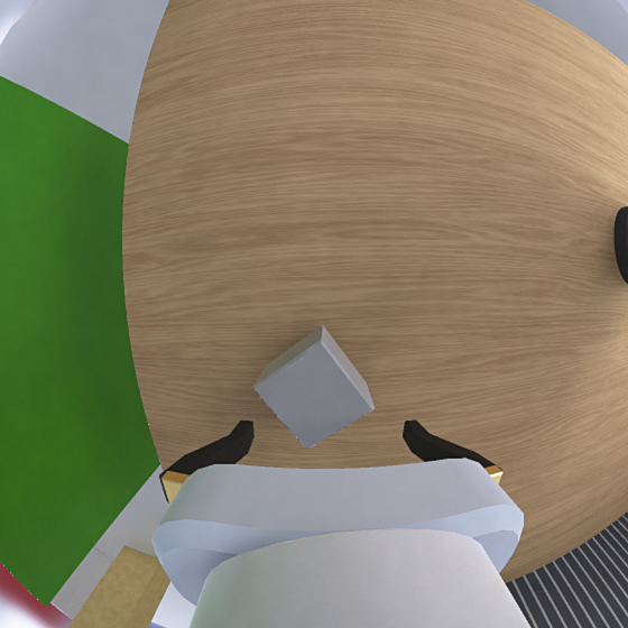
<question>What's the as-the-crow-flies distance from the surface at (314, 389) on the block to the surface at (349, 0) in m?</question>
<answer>Approximately 0.342 m.</answer>
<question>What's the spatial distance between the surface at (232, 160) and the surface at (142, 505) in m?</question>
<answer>Close to 1.852 m.</answer>
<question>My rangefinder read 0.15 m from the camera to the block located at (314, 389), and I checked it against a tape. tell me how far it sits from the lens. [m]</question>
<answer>According to the information above, 0.15 m.</answer>
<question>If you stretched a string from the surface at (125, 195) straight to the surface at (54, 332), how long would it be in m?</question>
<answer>I get 0.413 m.</answer>
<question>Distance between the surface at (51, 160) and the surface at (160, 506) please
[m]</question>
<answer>It comes to 1.647 m.</answer>
